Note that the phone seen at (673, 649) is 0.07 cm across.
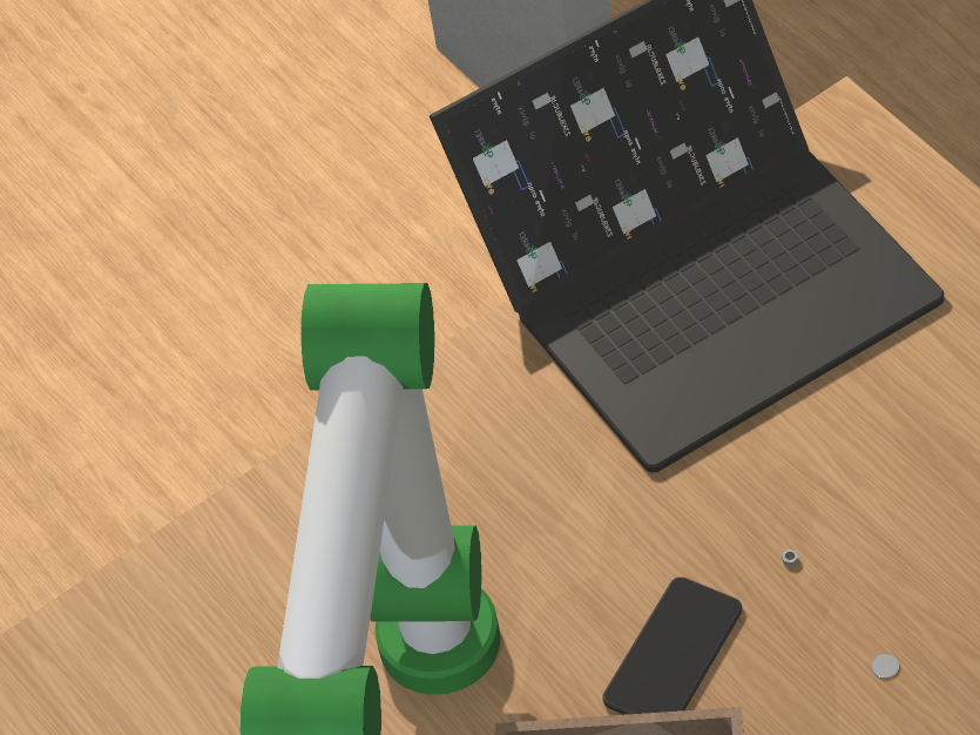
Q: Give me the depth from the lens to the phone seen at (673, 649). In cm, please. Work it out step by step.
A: 0.07 cm can't be right, so I'll go by the picture.
Real span: about 6.7 cm
Opposite edges: (640, 634), (705, 673)
Span in the image = sqrt((705 - 640)^2 + (673 - 634)^2) = 76 px
Focal length: about 2900 px
Distance = focal length * real span / span in the image = 2900 * 6.7 / 76 = 255.7 cm
